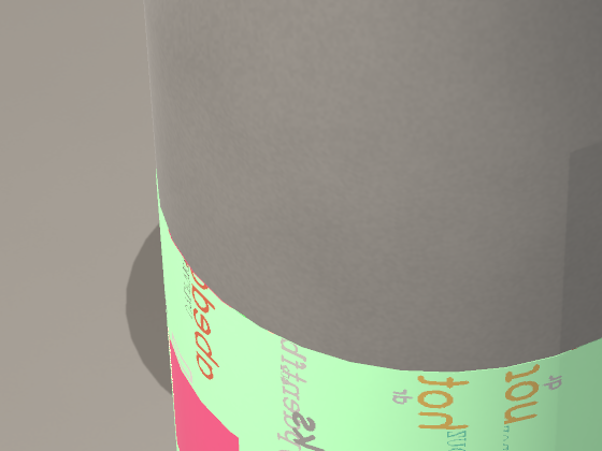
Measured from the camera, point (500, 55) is 38.5 cm away.
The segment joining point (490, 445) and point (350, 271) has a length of 3.6 cm.
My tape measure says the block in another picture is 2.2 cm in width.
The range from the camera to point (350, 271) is 40.5 cm.
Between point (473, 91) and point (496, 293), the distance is 3.1 cm.
